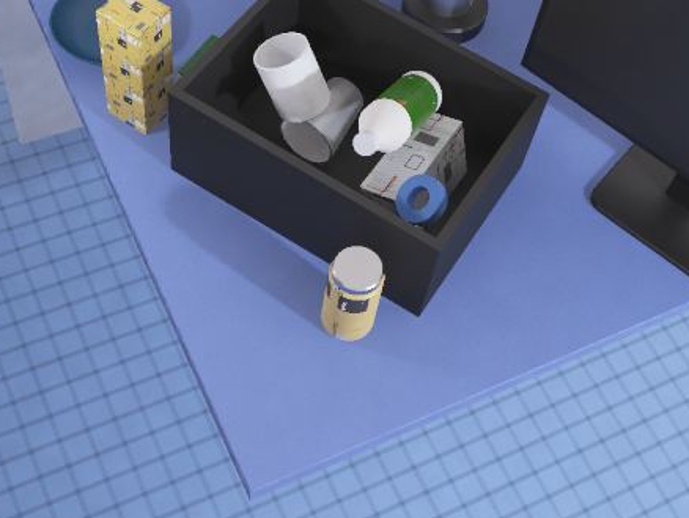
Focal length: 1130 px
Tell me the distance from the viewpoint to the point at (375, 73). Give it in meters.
Maybe 1.64 m.

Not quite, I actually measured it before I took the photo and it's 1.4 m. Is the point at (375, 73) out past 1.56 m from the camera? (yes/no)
No

